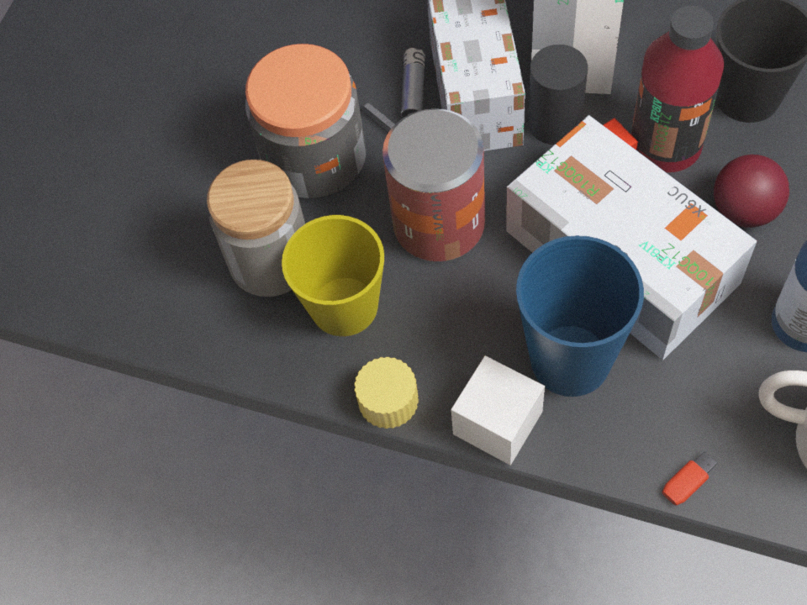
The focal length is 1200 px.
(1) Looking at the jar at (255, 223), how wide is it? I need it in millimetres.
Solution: 65 mm
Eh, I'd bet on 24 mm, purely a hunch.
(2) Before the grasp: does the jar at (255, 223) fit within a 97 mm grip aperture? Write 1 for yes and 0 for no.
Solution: 1
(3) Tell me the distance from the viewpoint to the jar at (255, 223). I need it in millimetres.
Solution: 868 mm
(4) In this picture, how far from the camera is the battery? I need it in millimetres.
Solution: 1023 mm
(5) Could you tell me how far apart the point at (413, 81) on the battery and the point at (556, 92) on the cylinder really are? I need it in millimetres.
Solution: 140 mm
